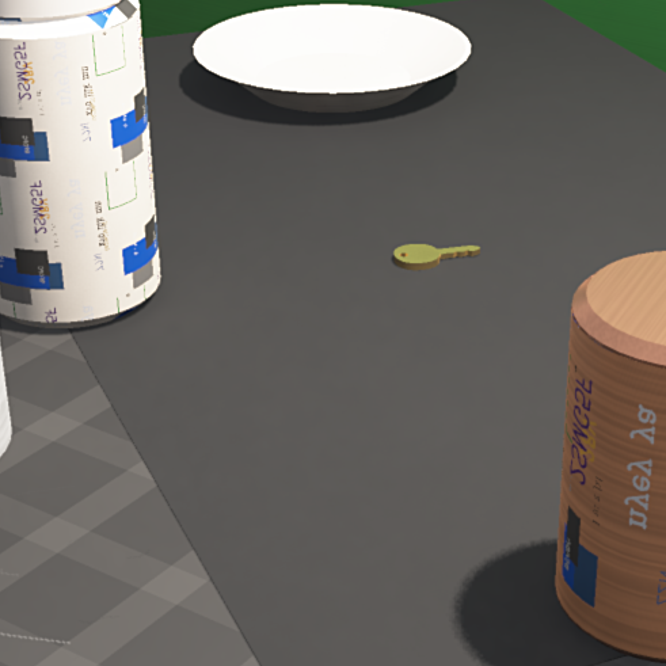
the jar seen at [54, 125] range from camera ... 67 cm
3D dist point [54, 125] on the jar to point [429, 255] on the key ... 18.6 cm
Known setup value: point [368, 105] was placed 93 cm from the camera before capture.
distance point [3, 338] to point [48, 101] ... 10.5 cm
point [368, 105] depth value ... 93 cm
